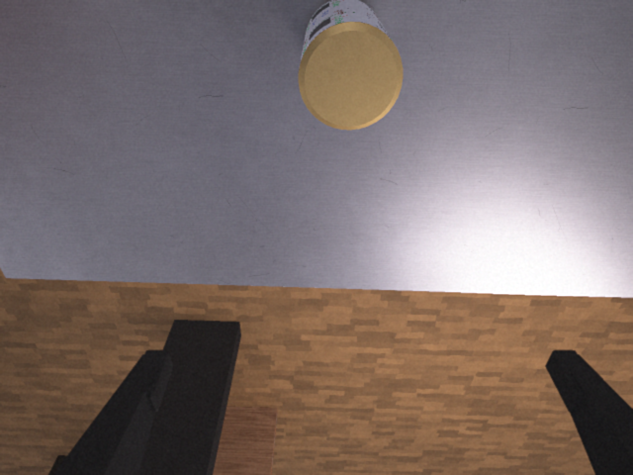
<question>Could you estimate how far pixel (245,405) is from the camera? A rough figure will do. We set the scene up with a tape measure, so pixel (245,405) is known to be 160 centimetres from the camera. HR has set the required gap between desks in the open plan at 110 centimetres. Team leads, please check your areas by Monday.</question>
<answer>160 centimetres.</answer>
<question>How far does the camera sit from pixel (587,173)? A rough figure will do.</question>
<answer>32 centimetres.</answer>
